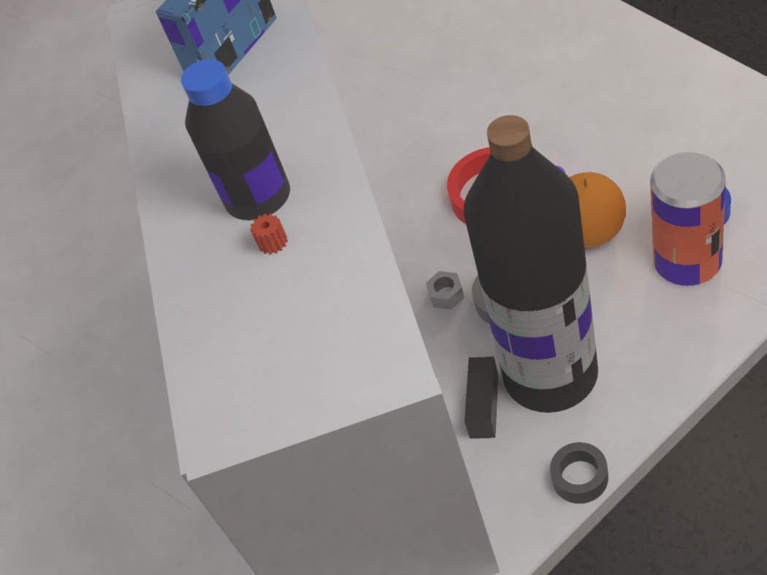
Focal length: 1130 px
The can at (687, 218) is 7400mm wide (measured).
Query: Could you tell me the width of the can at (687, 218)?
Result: About 63mm, going by the photo. Is 7400mm a typo?
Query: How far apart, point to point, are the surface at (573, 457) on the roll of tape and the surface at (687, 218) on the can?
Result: approx. 231mm
